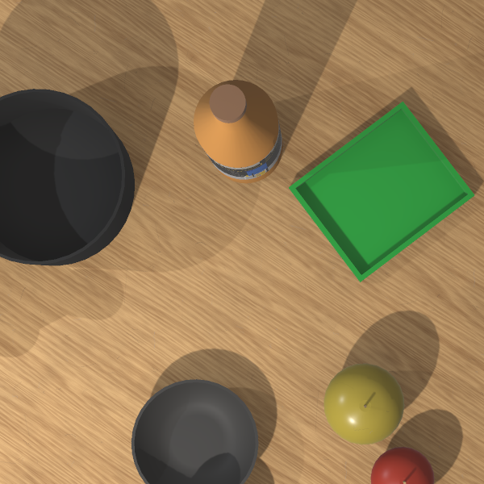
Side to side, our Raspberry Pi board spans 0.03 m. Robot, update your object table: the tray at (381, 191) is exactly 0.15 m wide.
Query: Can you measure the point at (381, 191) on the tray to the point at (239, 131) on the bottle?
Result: 0.28 m
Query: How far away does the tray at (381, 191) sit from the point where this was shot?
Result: 1.55 m
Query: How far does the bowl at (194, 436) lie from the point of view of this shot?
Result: 1.53 m
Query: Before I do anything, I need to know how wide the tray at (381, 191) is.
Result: 0.15 m
